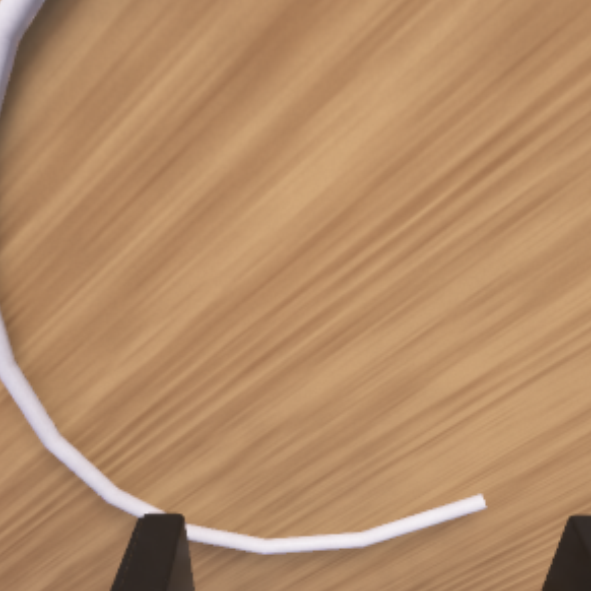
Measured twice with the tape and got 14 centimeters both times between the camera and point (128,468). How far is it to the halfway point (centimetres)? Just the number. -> 7
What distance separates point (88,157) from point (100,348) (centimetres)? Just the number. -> 4.1
